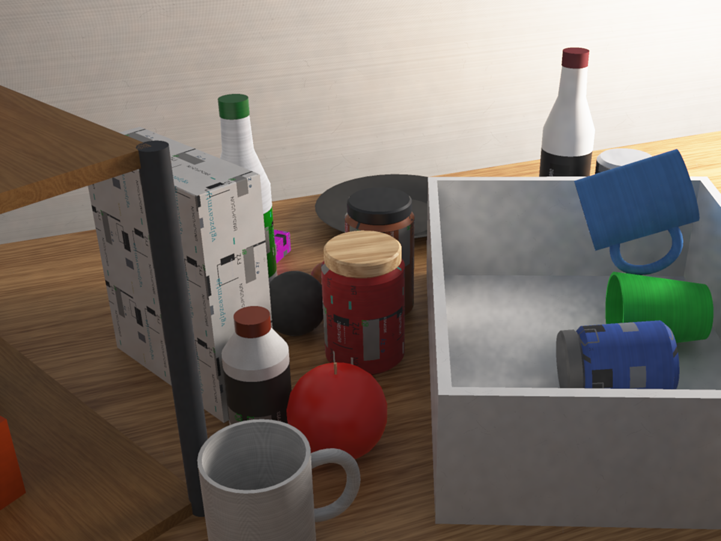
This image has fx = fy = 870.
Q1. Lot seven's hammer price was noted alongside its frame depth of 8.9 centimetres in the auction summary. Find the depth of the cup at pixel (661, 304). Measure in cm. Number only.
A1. 81.7

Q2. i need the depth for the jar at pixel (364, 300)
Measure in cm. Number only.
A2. 79

